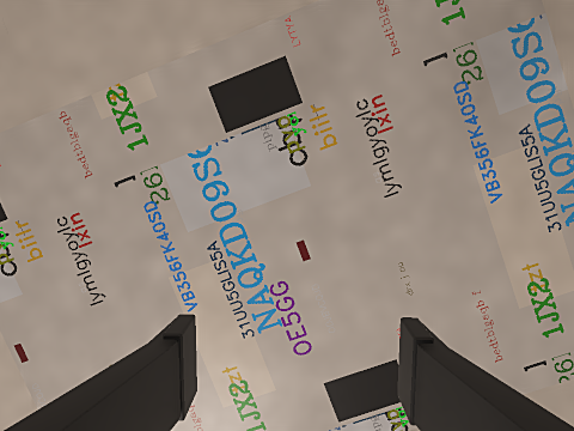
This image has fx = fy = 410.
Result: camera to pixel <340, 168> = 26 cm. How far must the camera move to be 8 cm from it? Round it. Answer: It works out to 18 cm.
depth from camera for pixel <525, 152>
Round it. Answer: Seen from the camera, pixel <525, 152> lies at a depth of 25 cm.
